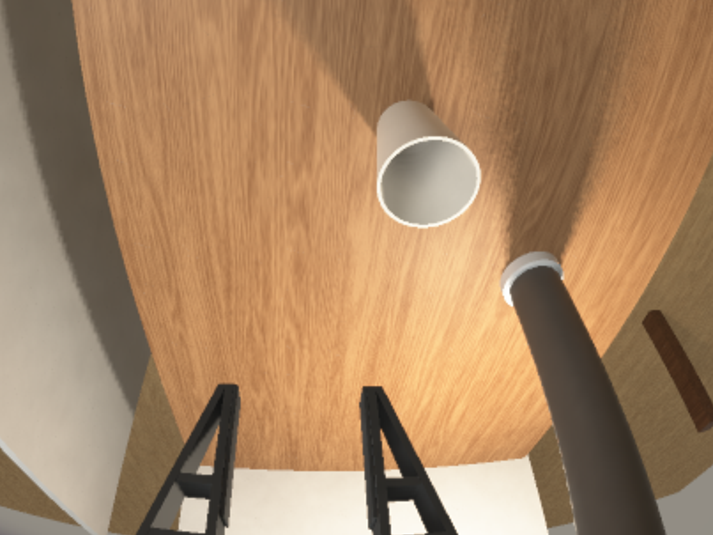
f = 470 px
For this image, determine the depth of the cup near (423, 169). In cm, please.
46.8 cm
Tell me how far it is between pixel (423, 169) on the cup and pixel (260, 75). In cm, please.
18.6 cm
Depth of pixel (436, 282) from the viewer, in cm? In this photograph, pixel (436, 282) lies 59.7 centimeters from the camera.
59.7 cm
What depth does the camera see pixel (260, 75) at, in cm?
40.2 cm
